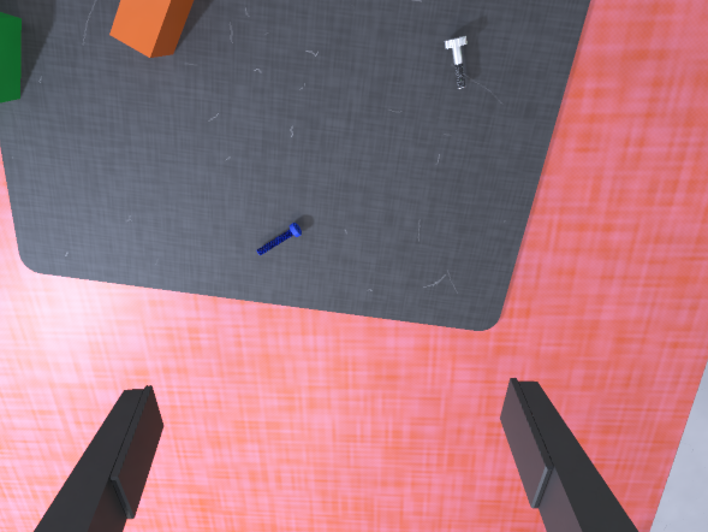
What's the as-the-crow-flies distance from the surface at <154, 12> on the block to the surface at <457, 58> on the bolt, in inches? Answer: Roughly 6.4 in in a straight line.
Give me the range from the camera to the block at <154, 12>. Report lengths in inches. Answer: Estimated at 10.2 in.
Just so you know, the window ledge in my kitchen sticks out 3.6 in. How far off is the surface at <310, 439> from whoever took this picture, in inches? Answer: About 16.7 in.
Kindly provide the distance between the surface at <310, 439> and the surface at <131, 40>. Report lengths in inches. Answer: roughly 12.5 in
